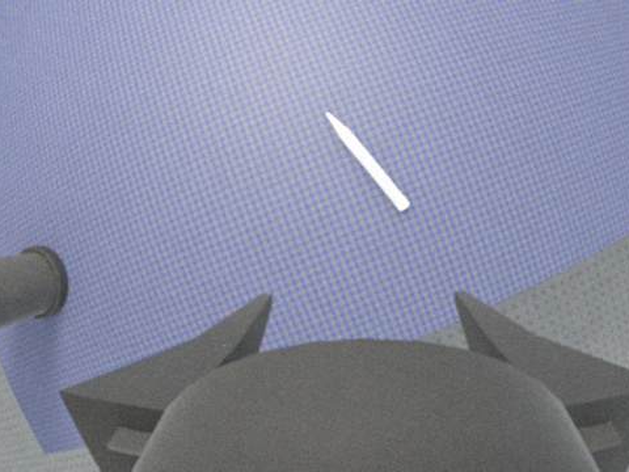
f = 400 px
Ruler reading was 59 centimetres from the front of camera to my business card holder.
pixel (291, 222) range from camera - 42 centimetres
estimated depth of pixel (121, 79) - 42 centimetres
